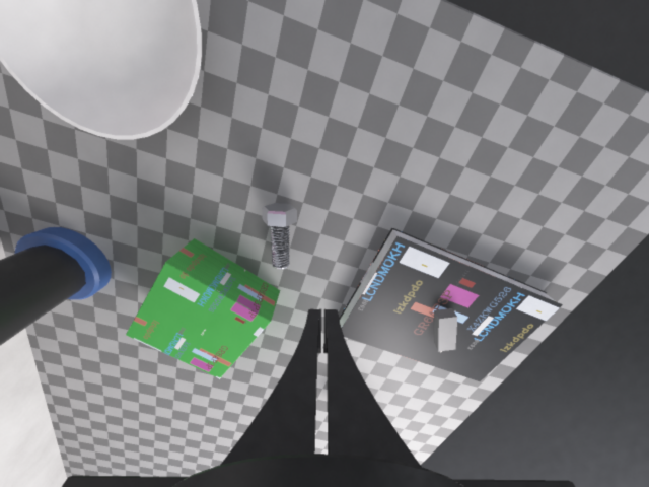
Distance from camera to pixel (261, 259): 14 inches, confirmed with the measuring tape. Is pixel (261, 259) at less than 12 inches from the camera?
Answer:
No
